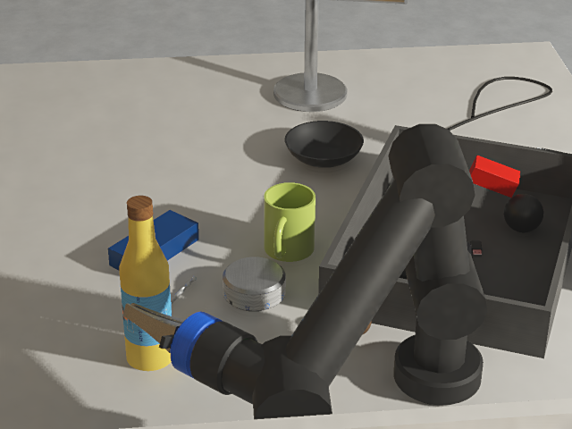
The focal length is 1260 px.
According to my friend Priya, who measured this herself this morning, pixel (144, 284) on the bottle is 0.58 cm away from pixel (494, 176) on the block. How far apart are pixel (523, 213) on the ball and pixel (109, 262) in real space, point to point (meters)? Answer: Around 0.59 meters, point to point.
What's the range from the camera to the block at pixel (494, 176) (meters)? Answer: Estimated at 1.81 meters.
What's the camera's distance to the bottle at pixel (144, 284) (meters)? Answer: About 1.5 meters.
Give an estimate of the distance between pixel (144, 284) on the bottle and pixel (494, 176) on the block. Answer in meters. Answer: Roughly 0.58 meters. The 0.58 cm figure must have the wrong number or unit.
